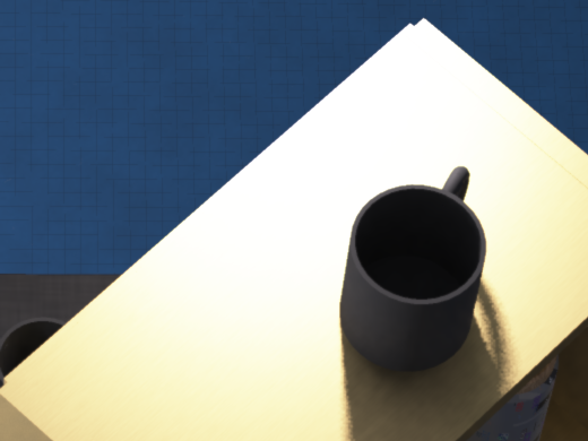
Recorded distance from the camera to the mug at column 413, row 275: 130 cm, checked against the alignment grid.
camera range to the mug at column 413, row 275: 130 cm.
